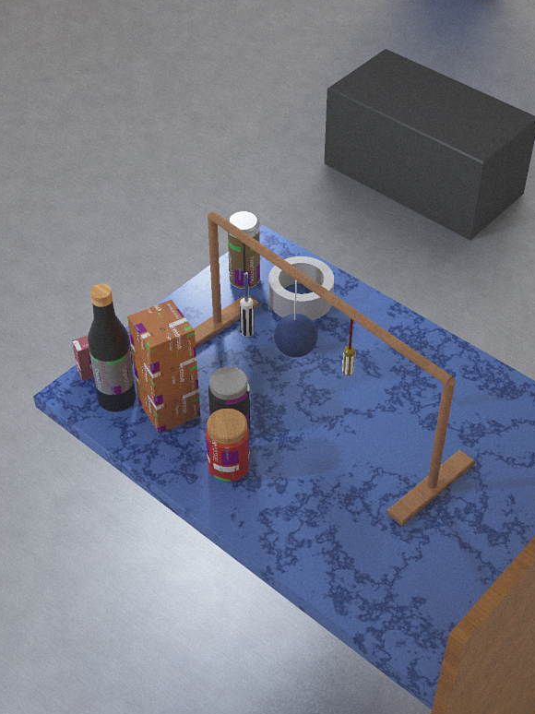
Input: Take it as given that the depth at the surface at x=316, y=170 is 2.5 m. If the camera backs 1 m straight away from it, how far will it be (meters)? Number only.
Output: 3.5
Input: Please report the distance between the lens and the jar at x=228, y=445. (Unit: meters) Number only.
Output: 1.26
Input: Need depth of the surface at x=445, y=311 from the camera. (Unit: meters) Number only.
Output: 2.2
